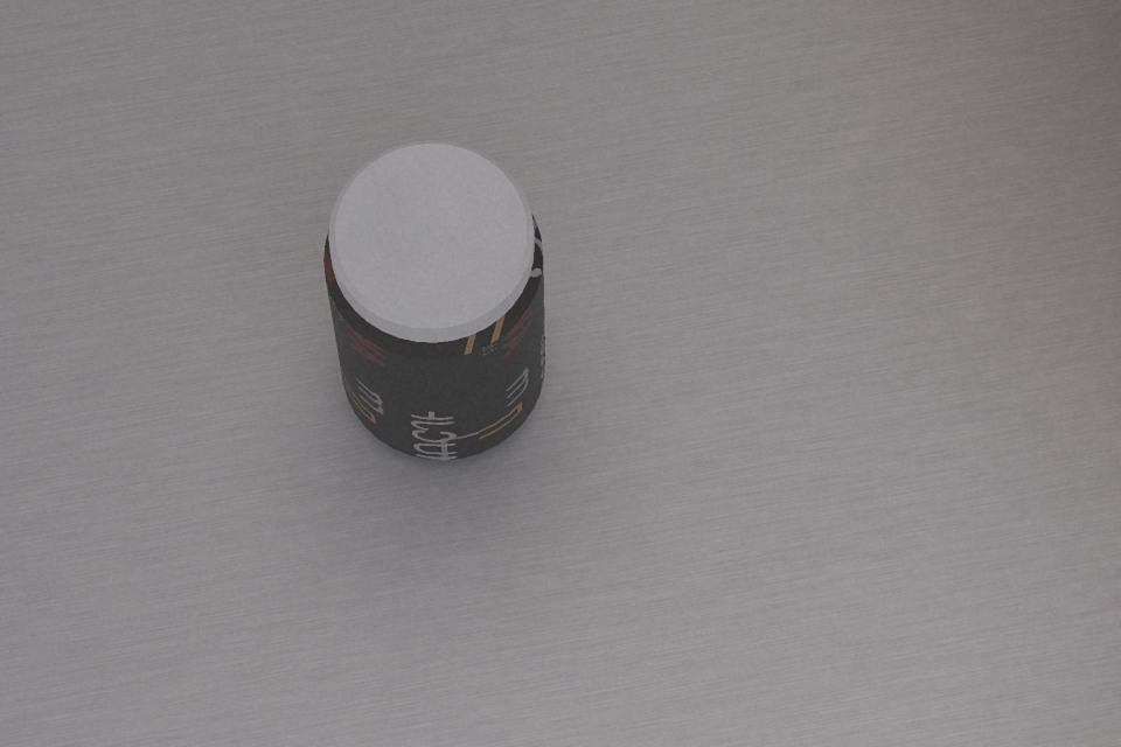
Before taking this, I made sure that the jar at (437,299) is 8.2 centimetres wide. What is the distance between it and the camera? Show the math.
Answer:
True span = 8.2 cm (your figure)
Opposite edges: (329, 302), (543, 297)
Apparent span = √((543 - 329)² + (302 - 297)²) = 214 px
Focal length ≈ 3580 px
Distance from the camera = focal length · true span / apparent span = 3580 · 8.2 / 214 = 137.2 cm
